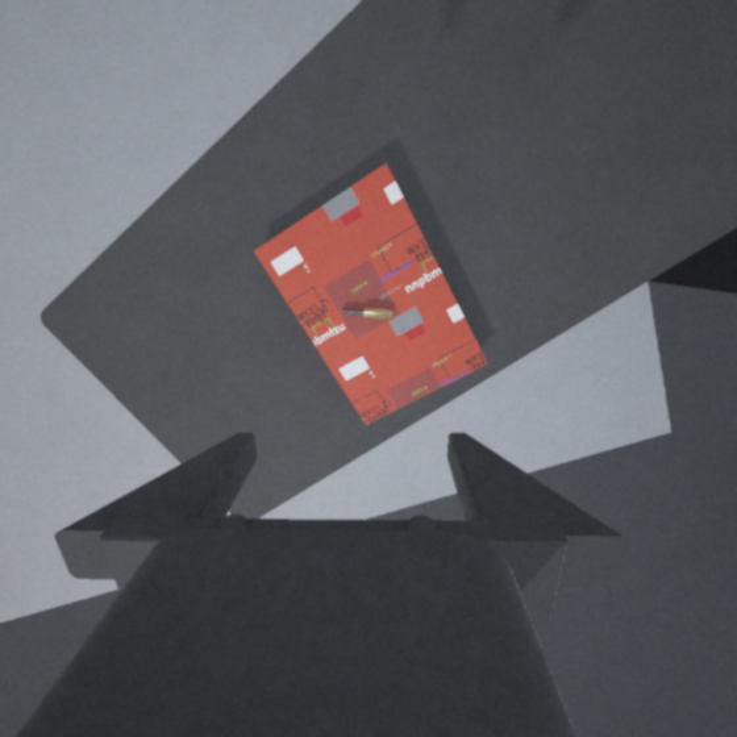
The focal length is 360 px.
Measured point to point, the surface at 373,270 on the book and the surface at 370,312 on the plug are 1.3 inches apart.
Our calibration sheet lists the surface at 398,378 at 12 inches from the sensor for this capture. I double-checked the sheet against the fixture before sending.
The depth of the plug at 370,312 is 11 inches.
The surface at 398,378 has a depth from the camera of 12 inches.
